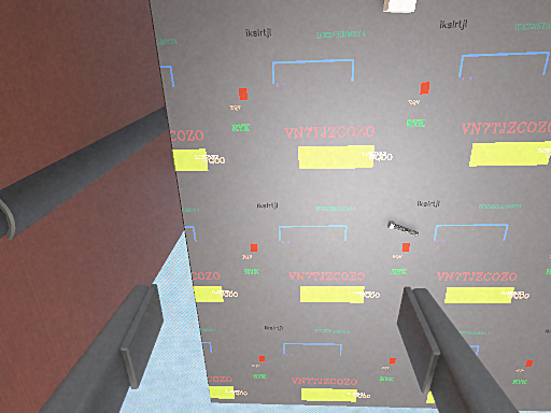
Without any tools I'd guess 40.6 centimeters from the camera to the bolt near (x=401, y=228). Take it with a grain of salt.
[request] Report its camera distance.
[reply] 46.7 centimeters
